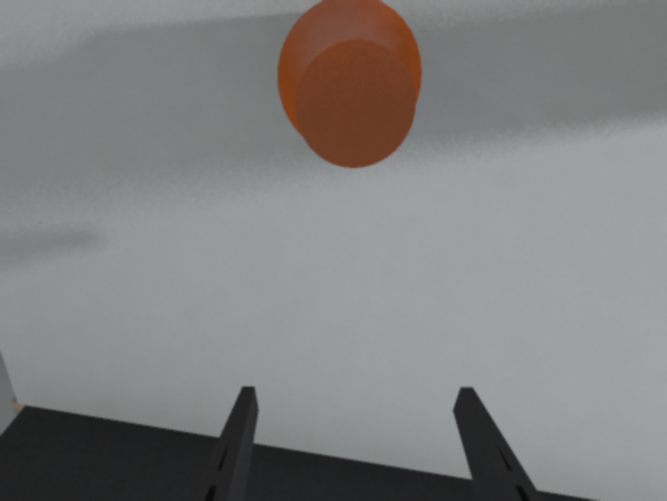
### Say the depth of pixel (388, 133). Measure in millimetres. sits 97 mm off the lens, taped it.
Using the given value, 97 mm.

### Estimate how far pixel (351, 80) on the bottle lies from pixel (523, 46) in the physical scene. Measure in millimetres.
It comes to 209 mm.

